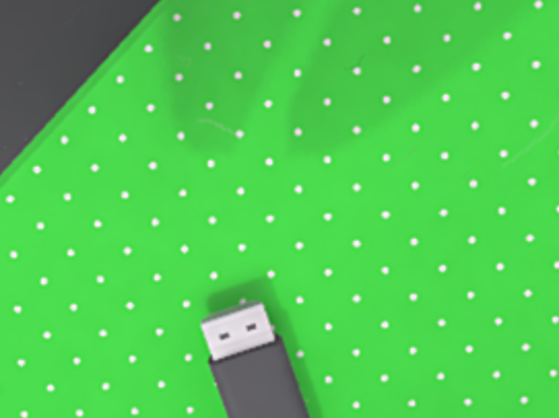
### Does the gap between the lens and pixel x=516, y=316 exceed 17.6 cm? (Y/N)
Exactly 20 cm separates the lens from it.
Y

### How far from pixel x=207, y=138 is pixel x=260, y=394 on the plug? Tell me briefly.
I get 5.8 cm.

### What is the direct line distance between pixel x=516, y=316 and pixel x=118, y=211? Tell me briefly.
It comes to 9.4 cm.

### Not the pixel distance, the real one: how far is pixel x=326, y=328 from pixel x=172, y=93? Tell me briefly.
Straight line: 6.5 cm.

